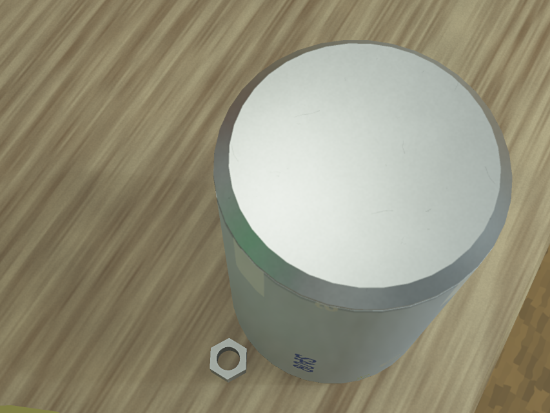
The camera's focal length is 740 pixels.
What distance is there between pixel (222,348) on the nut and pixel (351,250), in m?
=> 0.11 meters
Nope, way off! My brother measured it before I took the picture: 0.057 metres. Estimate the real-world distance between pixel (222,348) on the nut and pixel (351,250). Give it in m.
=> 0.057 meters
